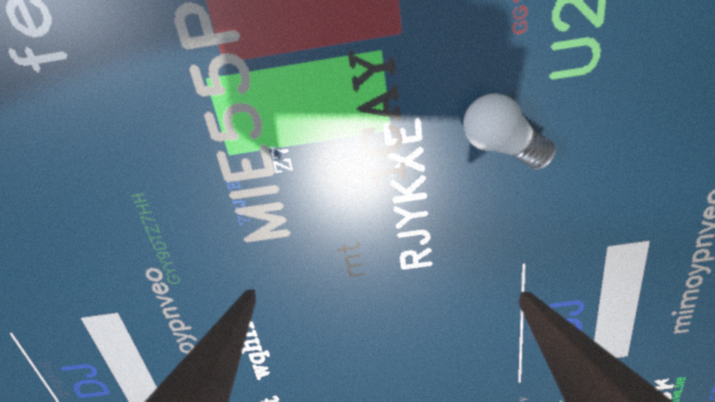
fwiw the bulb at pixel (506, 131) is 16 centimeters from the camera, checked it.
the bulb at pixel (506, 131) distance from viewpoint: 16 centimeters.
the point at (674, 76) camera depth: 17.6 centimeters.
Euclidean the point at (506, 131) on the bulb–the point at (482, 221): 6.2 centimeters.
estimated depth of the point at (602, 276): 22.2 centimeters.
